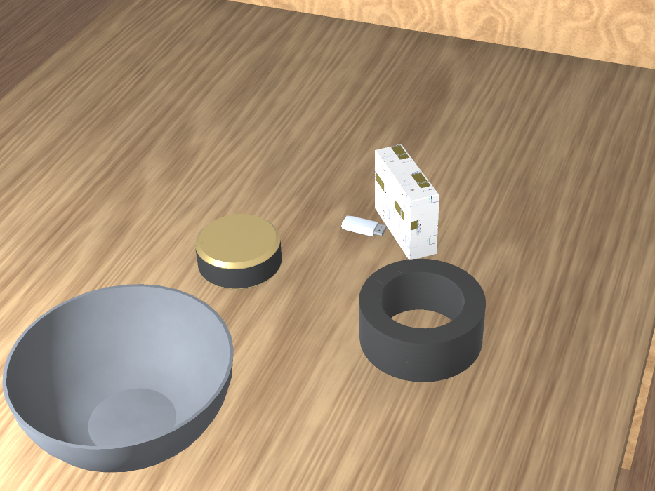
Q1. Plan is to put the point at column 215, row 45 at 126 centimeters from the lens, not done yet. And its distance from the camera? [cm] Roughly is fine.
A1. 144

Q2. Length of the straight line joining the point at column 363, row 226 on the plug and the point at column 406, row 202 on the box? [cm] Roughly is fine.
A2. 8

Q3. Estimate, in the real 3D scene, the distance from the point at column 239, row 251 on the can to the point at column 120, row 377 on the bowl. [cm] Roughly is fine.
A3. 17

